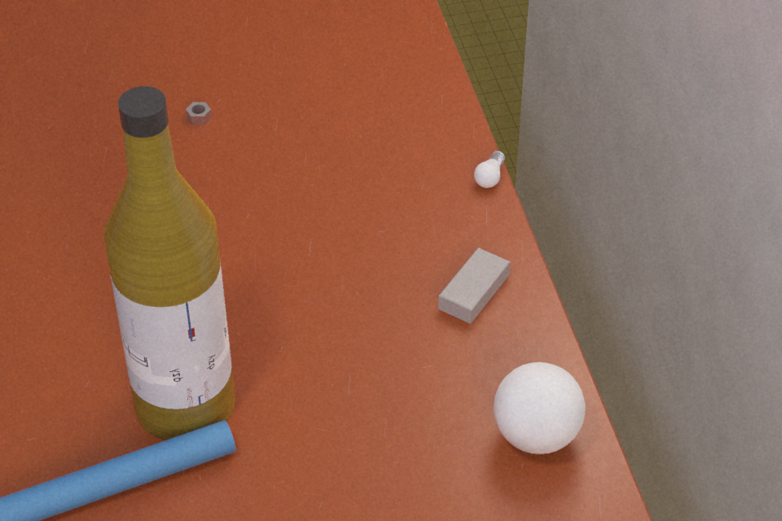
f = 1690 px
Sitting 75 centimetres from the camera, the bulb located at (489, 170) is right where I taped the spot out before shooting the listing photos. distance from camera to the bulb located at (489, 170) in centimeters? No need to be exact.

75 centimetres.

